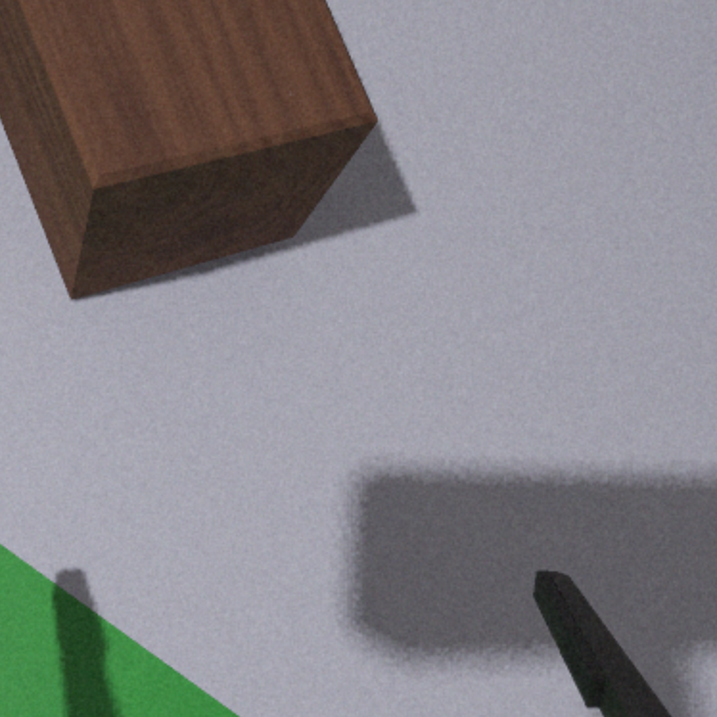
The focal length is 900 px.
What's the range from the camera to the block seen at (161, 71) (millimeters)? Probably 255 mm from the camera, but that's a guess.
Roughly 137 mm.
